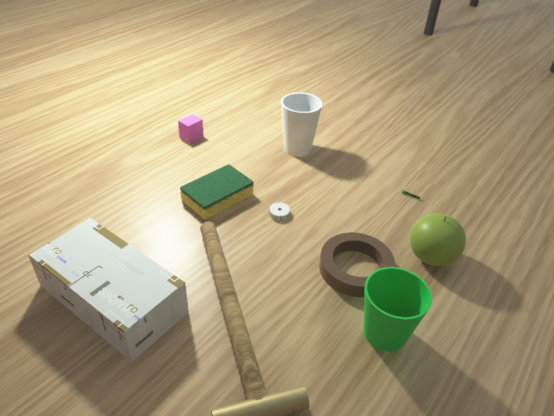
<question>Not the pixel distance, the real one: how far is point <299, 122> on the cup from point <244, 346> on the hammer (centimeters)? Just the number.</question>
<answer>45.9</answer>
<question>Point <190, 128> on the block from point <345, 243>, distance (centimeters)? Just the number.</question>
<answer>41</answer>
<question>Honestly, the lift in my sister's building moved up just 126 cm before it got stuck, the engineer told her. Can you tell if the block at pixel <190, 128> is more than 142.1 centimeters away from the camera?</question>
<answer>no</answer>
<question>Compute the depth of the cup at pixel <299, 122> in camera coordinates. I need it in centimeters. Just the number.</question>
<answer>92.1</answer>
